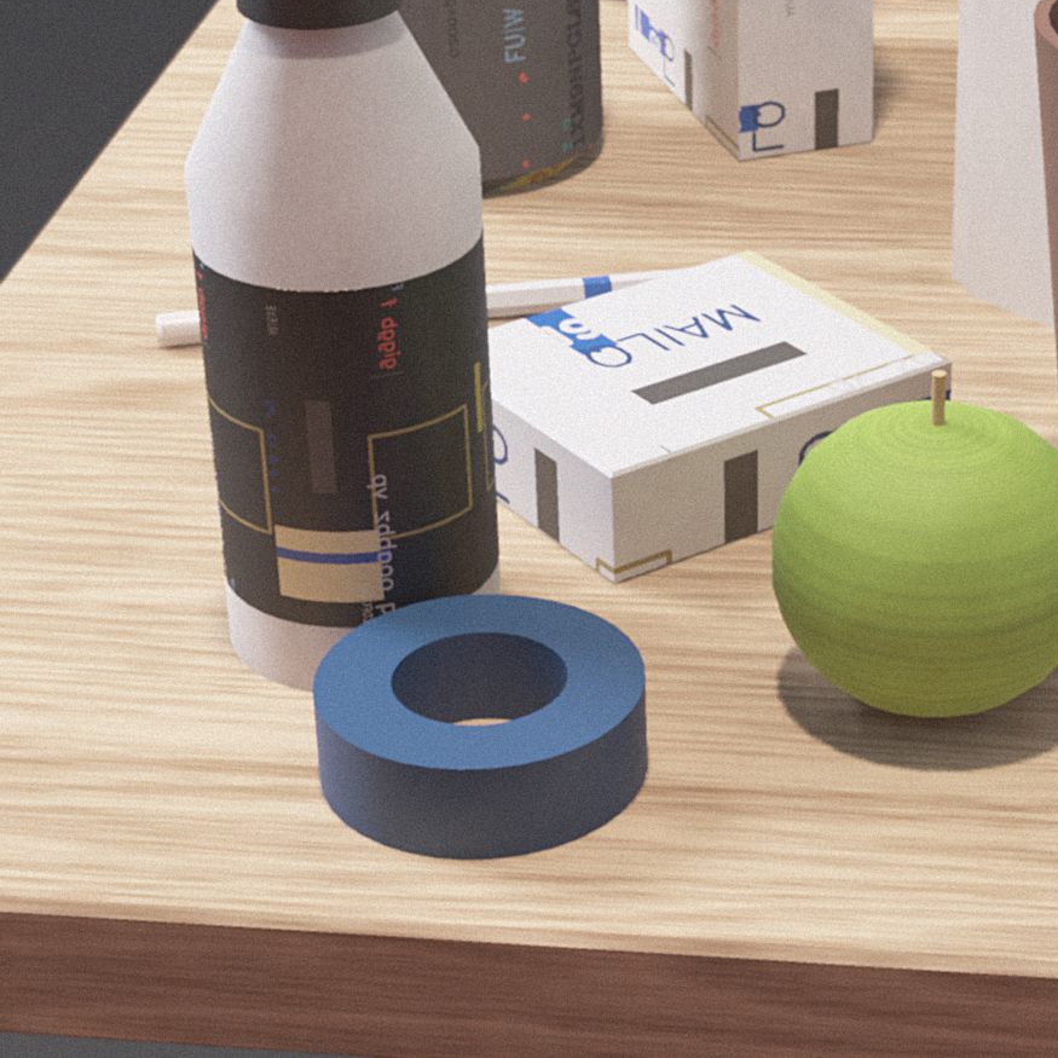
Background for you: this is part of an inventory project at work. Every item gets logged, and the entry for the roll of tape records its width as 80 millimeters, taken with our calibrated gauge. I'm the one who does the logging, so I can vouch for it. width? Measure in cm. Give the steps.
Real size = 8.0 cm (your figure)
There's nothing to calculate: the width is 8.0 cm.
